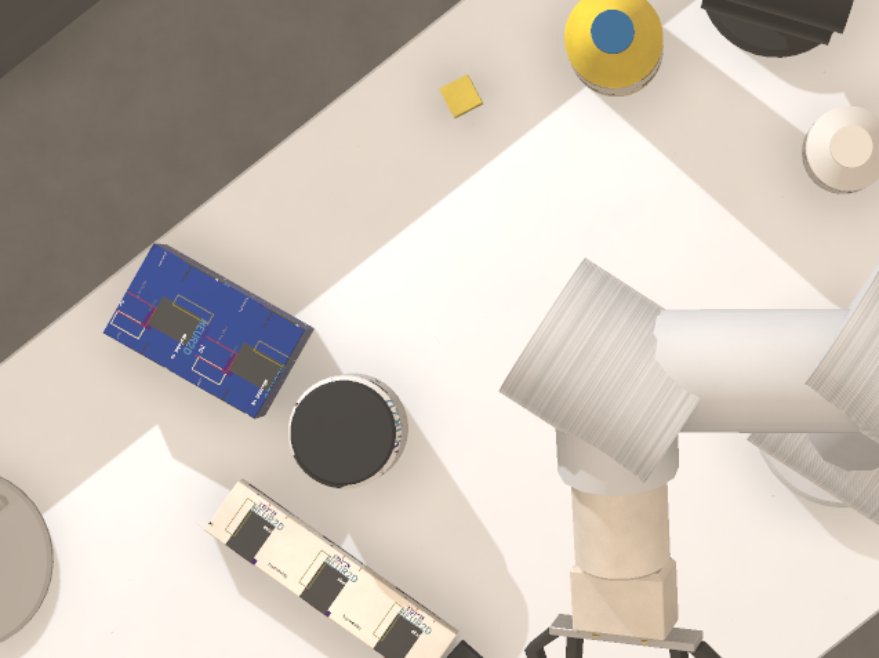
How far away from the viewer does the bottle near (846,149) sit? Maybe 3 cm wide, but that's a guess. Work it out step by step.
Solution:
Real size ~ 6.4 cm
Opposite edges: (814, 182), (878, 119)
Size in the image = sqrt((878 - 814)**2 + (182 - 119)**2) = 90 px
Focal length ~ 3990 px
Distance = focal length * real size / size in the image = 3990 * 6.4 / 90 = 283.7 cm
